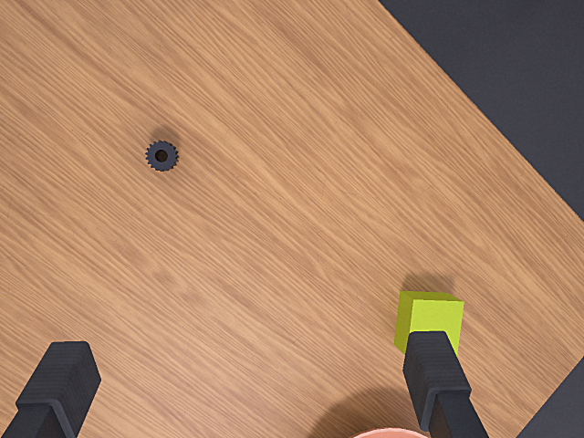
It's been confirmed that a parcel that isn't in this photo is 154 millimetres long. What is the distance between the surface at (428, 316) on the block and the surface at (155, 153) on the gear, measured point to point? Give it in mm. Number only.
281
